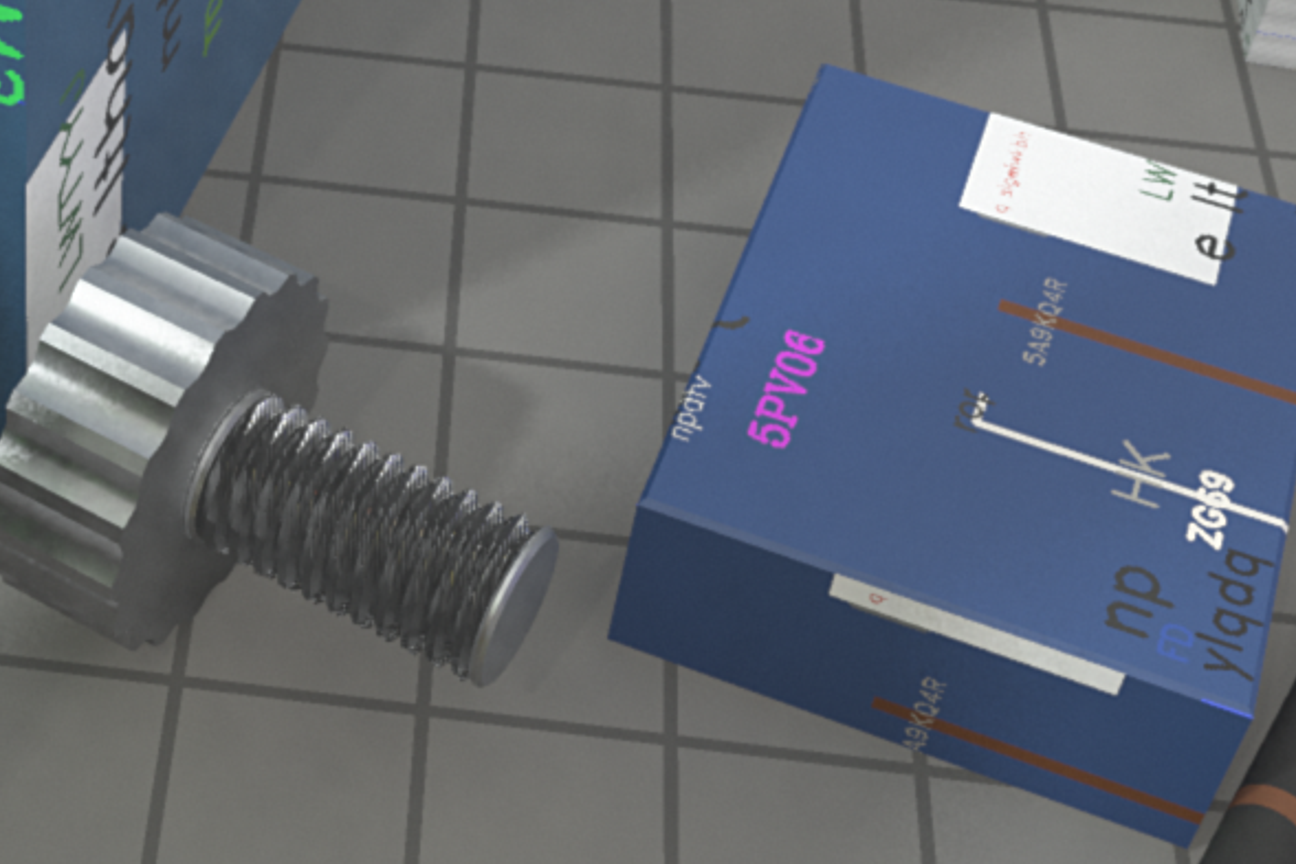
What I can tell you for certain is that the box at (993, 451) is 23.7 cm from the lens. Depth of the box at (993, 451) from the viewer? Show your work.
Depth: about 23.7 cm (given)
There's nothing to calculate: the depth is 23.7 cm.
